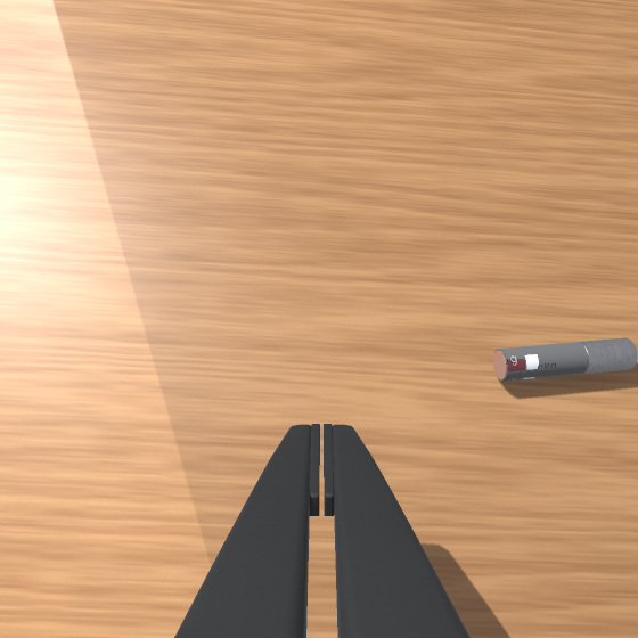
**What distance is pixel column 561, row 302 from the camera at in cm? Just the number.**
18.9

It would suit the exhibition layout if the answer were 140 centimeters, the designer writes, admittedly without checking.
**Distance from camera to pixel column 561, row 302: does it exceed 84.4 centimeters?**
no

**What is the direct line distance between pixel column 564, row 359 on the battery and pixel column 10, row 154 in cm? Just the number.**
20.3

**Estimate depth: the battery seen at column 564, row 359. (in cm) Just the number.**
17.1

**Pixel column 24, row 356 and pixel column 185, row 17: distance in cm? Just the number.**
15.2

